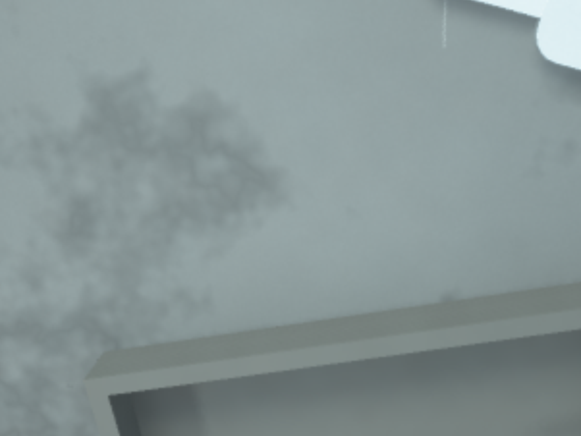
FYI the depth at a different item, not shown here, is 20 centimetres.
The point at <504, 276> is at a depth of 17 centimetres.
